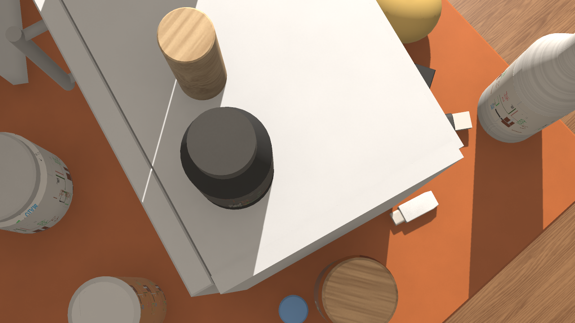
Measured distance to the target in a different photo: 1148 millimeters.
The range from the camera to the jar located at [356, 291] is 577 millimeters.
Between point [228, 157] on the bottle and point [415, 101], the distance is 140 millimeters.
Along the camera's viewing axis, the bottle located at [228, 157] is 335 millimeters out.
